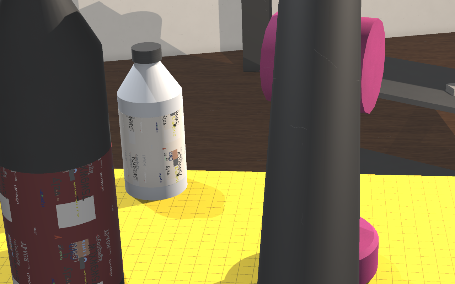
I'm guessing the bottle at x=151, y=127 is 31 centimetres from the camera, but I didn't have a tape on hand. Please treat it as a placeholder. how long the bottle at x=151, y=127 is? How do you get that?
Depth ≈ 90.6 cm
Edges: (146, 42), (156, 199)
Size in the image = √((156 - 146)² + (199 - 42)²) = 157 px
Focal length ≈ 890 px
Real size = depth · size in the image / focal length = 90.6 · 157 / 890 = 16.0 cm
